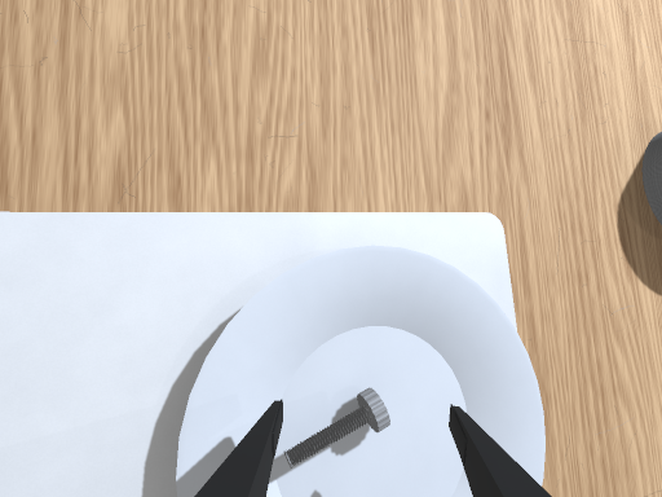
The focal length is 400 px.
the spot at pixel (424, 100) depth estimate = 24.3 centimeters
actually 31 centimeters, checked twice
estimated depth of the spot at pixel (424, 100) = 31 centimeters
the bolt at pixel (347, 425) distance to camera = 23.2 centimeters
